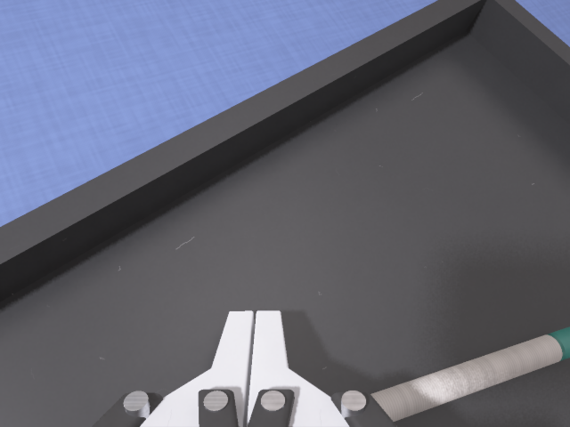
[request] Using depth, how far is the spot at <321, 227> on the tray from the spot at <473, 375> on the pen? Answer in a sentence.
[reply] In the real scene, the spot at <321, 227> on the tray and the spot at <473, 375> on the pen are separated by 55 mm, point to point.
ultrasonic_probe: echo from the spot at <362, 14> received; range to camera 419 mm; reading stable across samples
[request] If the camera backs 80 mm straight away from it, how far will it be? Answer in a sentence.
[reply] That comes to 499 mm.
